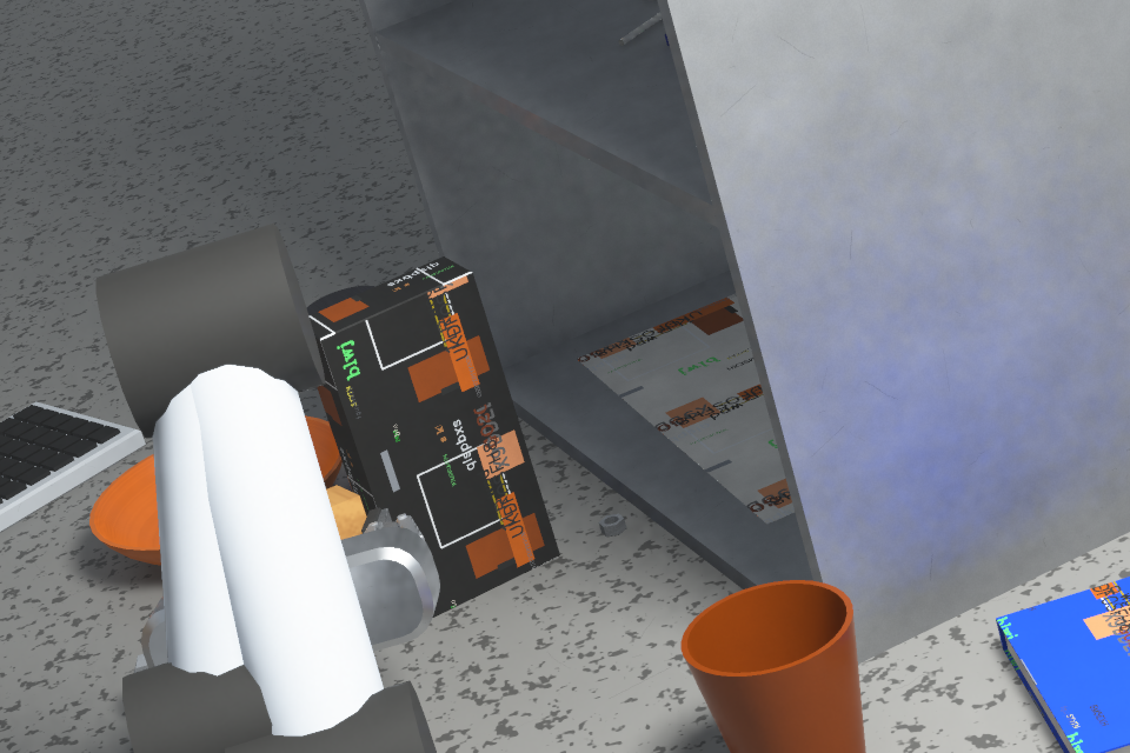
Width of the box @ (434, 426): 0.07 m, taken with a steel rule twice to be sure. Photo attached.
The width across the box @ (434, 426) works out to 0.07 m.
